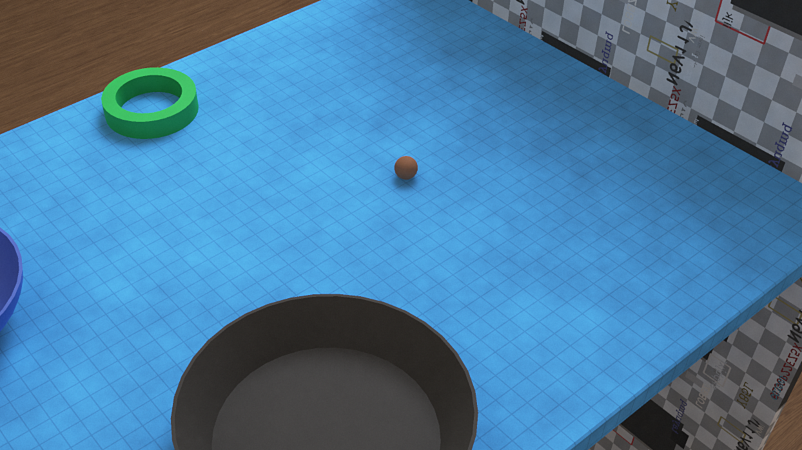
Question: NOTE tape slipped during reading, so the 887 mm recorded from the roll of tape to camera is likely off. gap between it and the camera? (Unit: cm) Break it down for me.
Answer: Physical size ≈ 10.5 cm
Opposite edges: (104, 110), (197, 95)
Size in the image = √((197 − 104)² + (110 − 95)²) = 94 px
Focal length ≈ 950 px
Depth = focal length × physical size / size in the image = 950 × 10.5 / 94 = 106.1 cm
